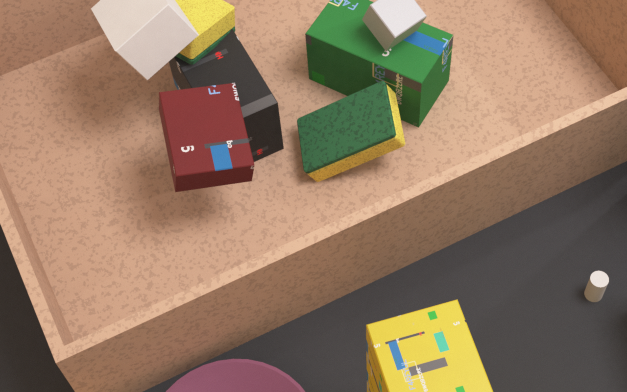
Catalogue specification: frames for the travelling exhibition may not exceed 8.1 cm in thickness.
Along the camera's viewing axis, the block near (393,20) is 97.4 cm out.
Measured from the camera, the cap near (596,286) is 92.3 cm away.
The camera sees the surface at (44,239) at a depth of 100.5 cm.
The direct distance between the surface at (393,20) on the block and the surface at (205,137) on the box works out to 20.5 cm.
